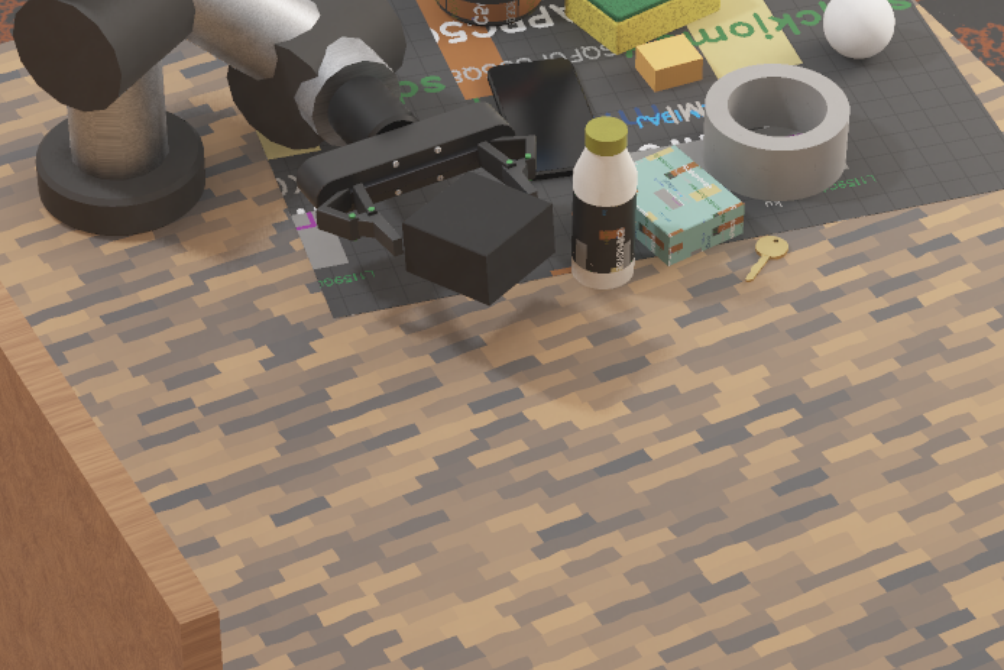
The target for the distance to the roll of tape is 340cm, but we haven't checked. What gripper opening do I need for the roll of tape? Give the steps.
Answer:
Depth ≈ 260.2 cm
Endpoints: (703, 132), (847, 132)
Size in the image = 847 − 703 = 144 px
Focal length ≈ 3460 px
Real size = depth × size in the image ÷ focal length = 260.2 × 144 ÷ 3460 = 10.8 cm
